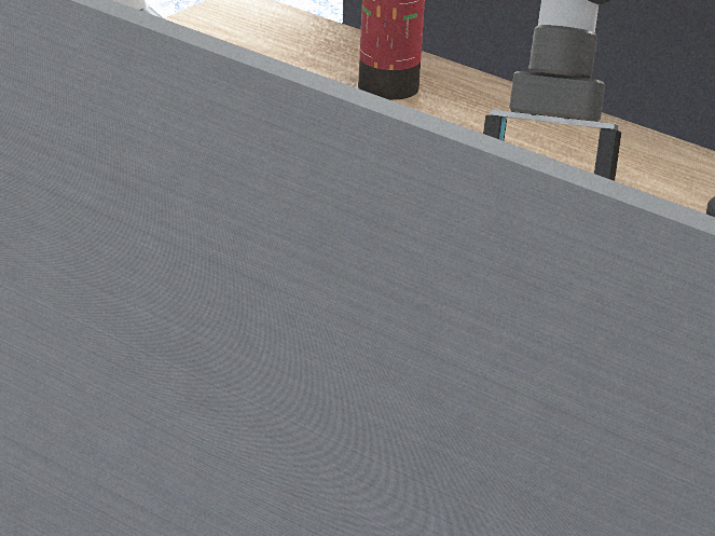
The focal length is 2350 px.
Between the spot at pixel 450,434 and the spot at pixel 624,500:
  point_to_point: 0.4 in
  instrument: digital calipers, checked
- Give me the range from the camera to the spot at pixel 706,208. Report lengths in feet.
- 8.5 ft
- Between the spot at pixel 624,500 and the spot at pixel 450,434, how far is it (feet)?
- It looks closer to 0.4 ft, so I'd double-check that 0.4 in.
